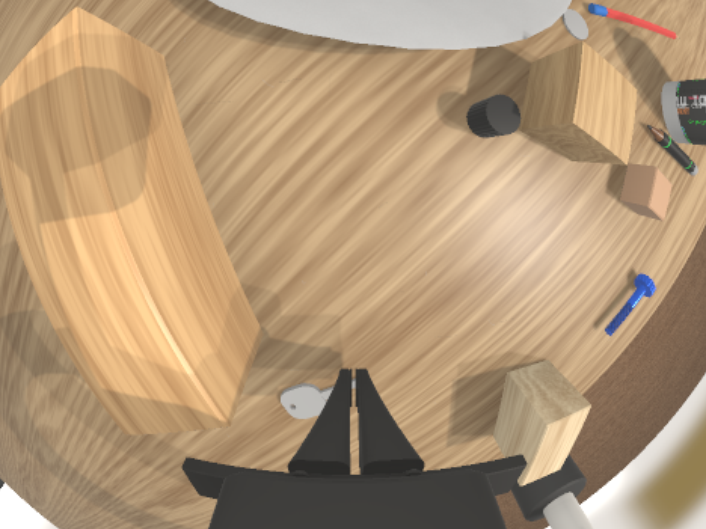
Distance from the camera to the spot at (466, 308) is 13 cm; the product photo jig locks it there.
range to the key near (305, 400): 13.6 cm
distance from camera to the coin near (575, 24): 8.9 cm
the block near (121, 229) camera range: 5.5 cm
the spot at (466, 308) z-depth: 13 cm
